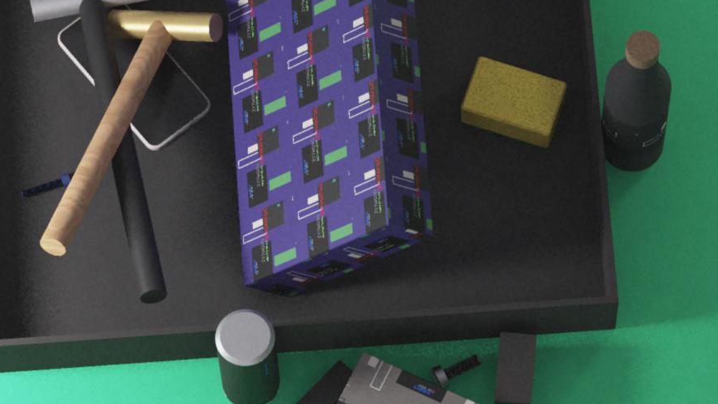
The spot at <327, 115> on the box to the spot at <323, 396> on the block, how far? about 0.26 m
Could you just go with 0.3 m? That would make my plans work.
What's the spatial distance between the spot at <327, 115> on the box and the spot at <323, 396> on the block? about 0.26 m
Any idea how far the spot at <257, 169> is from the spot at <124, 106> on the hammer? about 0.13 m
